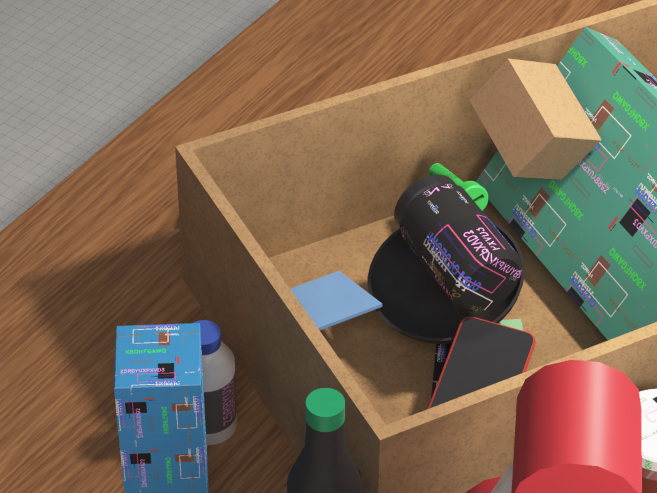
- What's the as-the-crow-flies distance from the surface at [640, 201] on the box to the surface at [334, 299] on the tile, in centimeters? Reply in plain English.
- Somewhere around 30 cm.
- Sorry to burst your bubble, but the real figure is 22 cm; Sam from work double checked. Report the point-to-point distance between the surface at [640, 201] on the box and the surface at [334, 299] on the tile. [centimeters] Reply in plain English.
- 22 cm
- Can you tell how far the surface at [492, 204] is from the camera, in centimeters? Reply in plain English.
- The camera is 148 cm from the surface at [492, 204].
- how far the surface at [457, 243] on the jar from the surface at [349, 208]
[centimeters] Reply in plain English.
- I get 17 cm.
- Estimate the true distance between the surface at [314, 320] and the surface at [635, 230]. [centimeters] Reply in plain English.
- 23 cm
